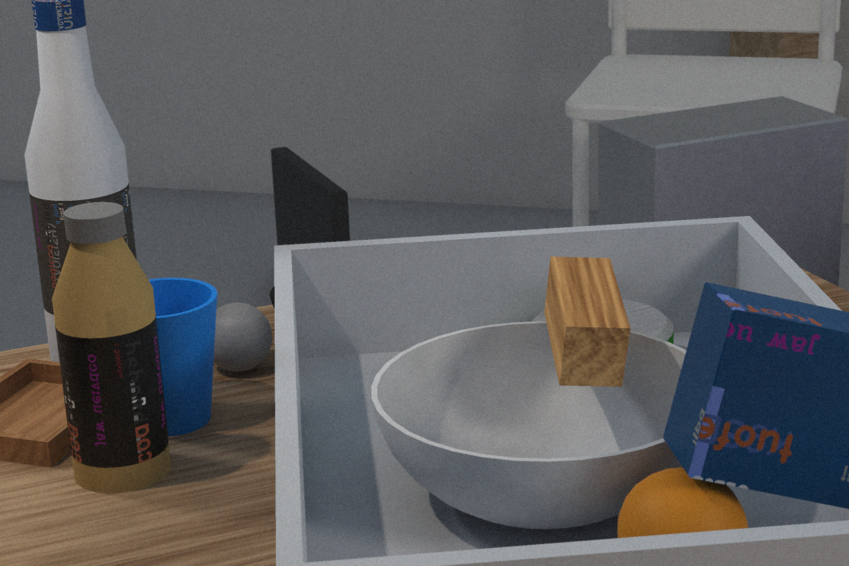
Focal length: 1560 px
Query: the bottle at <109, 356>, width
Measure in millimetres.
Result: 51 mm
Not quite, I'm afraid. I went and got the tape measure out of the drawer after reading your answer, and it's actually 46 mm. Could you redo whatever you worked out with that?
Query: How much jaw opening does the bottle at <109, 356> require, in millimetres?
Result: 46 mm
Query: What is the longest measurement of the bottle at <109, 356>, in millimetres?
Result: 139 mm
